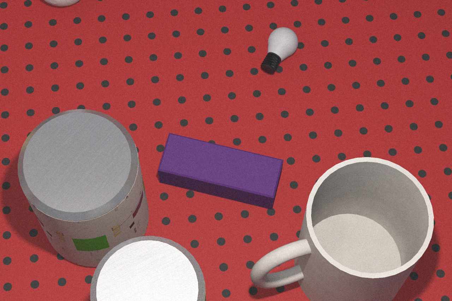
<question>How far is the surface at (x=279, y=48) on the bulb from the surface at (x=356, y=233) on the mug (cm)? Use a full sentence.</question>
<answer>Between the surface at (x=279, y=48) on the bulb and the surface at (x=356, y=233) on the mug, the distance is 15 cm.</answer>
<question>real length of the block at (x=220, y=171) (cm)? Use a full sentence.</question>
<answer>The overall length of the block at (x=220, y=171) works out to 8.3 cm.</answer>
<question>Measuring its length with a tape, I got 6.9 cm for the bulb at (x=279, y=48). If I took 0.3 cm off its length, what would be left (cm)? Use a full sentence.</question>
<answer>It works out to 6.6 cm.</answer>
